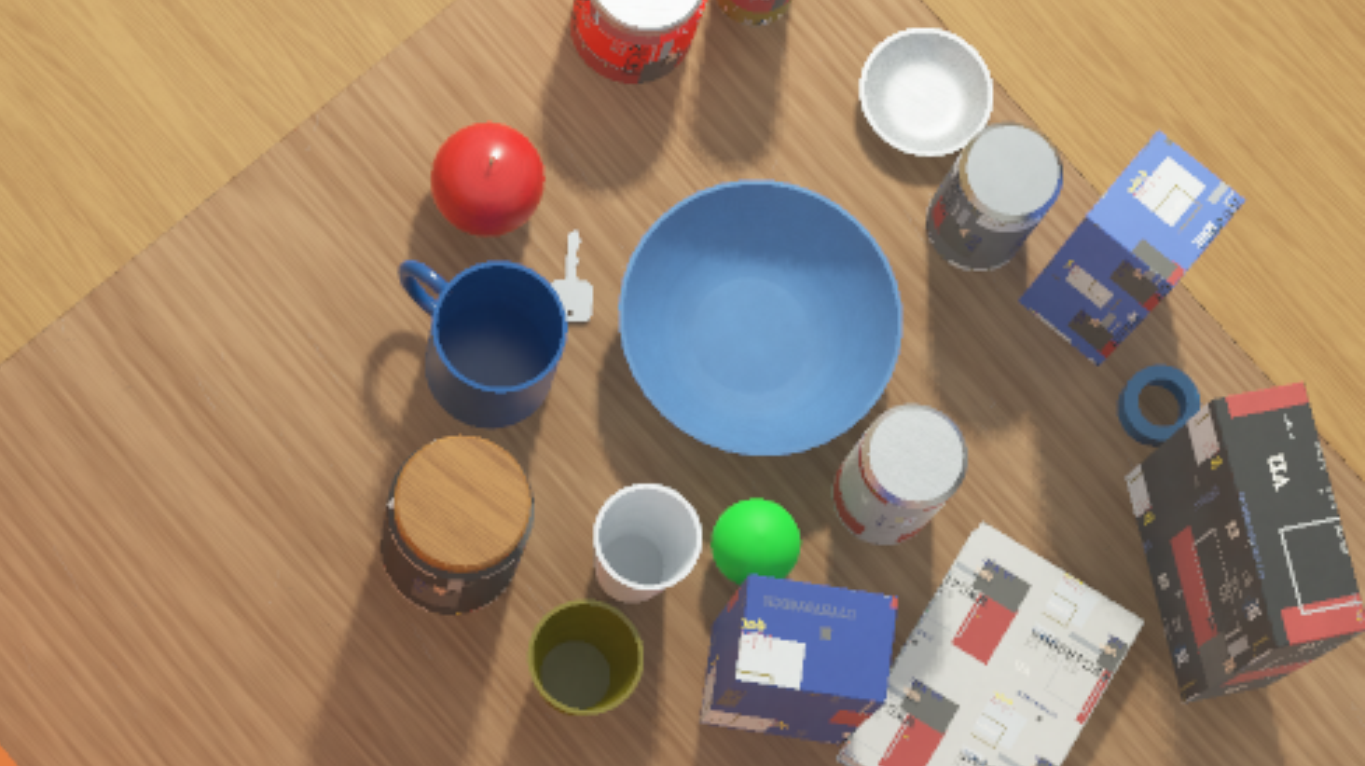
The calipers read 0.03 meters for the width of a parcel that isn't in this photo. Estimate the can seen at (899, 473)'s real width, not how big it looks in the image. 0.06 meters.
